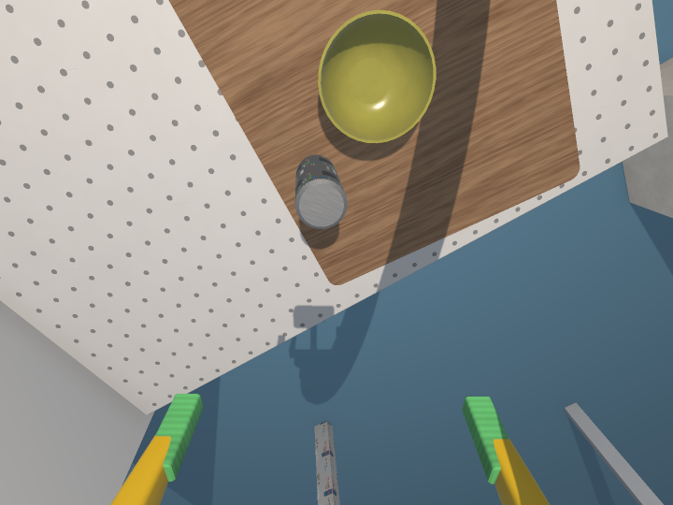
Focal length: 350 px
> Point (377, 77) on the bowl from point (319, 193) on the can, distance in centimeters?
18.4
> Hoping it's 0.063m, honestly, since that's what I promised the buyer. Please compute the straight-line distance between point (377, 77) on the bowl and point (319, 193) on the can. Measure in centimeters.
18.4
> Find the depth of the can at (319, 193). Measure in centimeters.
34.8
